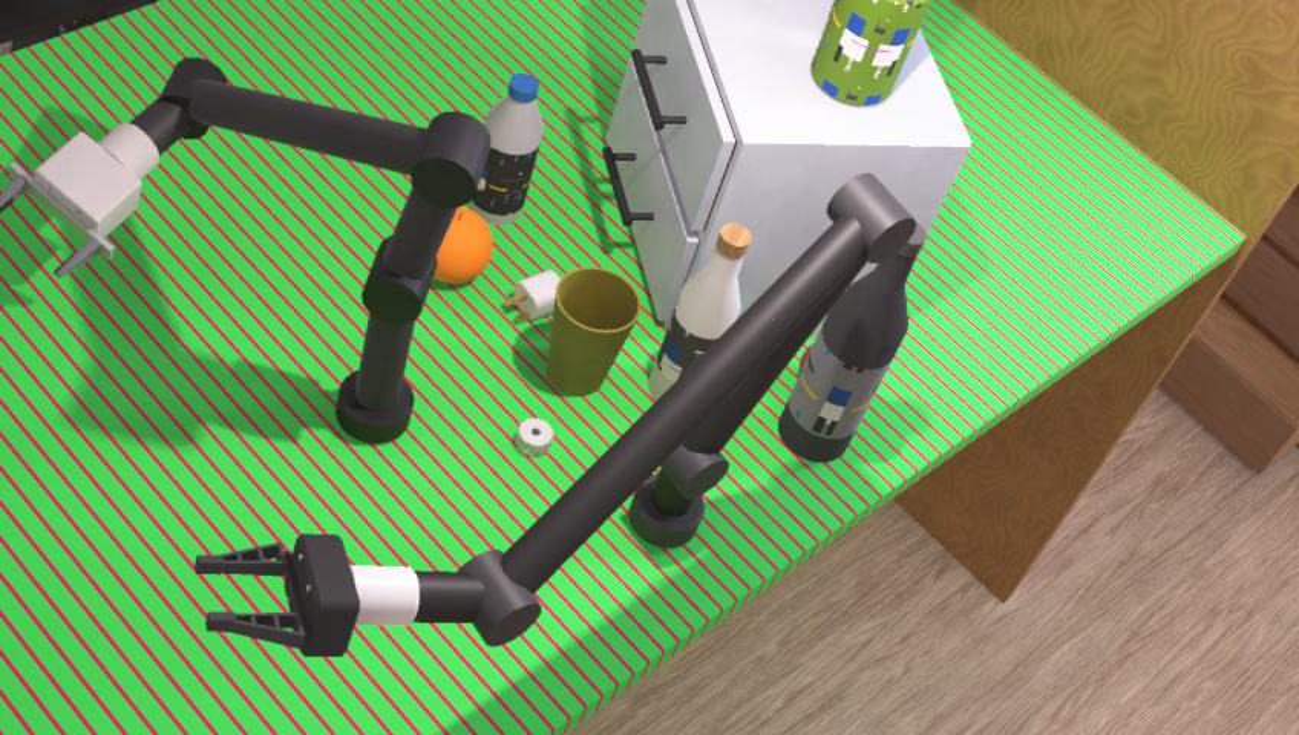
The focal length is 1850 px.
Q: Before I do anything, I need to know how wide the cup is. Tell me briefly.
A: The cup: about 7 cm.
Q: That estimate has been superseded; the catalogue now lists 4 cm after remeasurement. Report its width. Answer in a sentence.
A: It's 4 cm, as stated.
